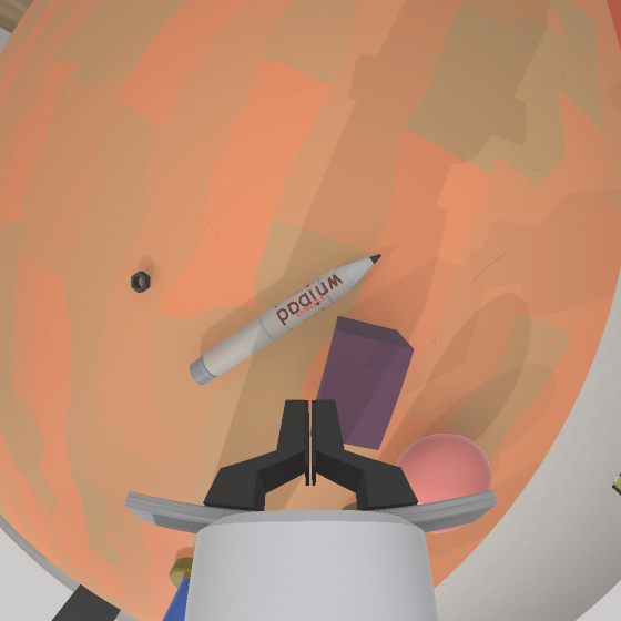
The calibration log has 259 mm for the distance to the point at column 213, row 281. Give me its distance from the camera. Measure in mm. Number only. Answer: 259
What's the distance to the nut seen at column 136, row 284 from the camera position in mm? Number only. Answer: 263
